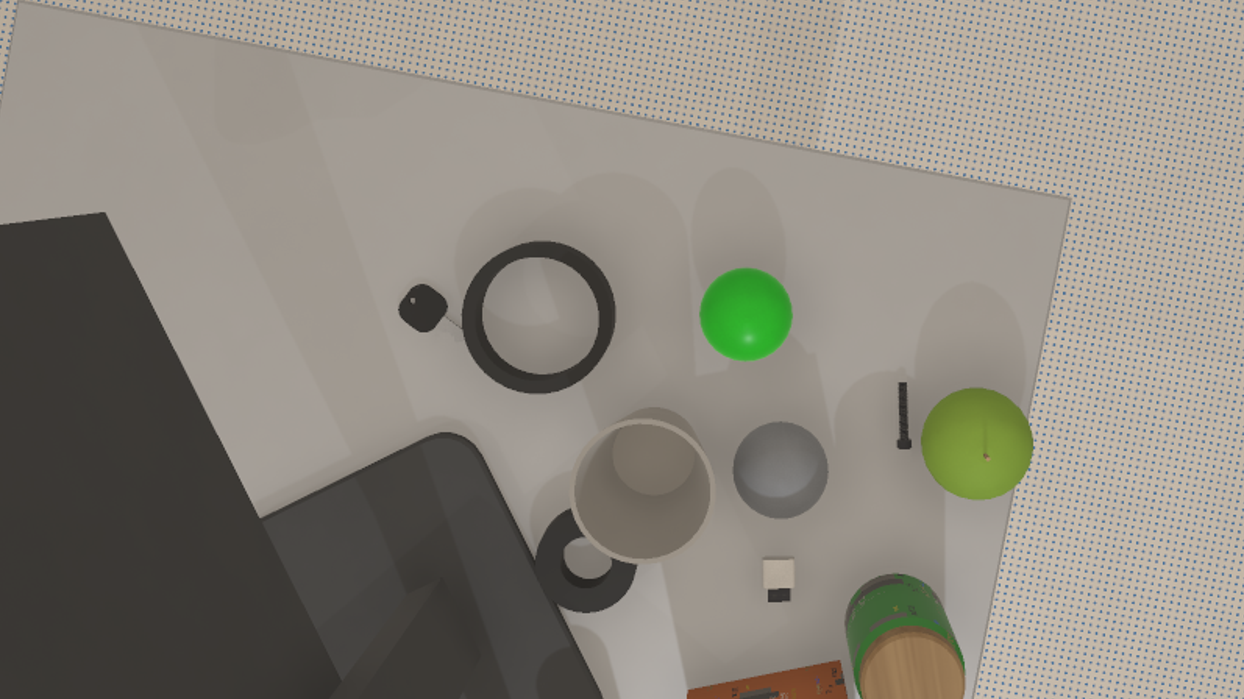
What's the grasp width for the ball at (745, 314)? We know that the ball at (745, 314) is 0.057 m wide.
0.057 m.

